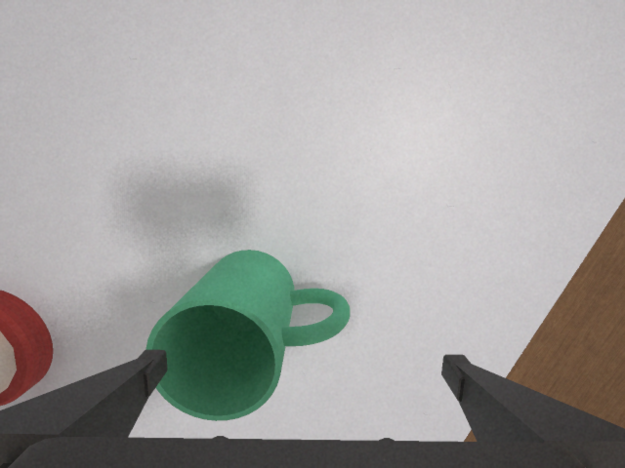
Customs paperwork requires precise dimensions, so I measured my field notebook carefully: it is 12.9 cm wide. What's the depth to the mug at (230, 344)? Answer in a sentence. The z-distance from the camera to the mug at (230, 344) is 22.4 cm.
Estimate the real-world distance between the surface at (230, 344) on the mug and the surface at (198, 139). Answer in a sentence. A straight line from the surface at (230, 344) on the mug to the surface at (198, 139) would be 14 cm long.
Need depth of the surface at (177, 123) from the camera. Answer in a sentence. Measured from the camera, the surface at (177, 123) is 21.7 cm away.
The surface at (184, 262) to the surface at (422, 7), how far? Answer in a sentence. As the crow flies, the surface at (184, 262) to the surface at (422, 7) is 22.9 cm.
